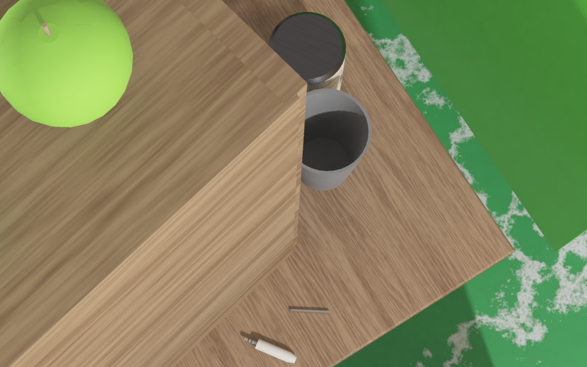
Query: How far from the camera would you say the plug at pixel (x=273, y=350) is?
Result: 100.4 cm
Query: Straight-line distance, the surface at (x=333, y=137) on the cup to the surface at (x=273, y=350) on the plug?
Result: 22.5 cm
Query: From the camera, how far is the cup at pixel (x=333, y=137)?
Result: 106 cm
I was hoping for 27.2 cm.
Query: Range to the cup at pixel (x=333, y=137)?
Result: 106 cm
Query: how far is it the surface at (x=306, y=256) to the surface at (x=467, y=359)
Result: 75.1 cm
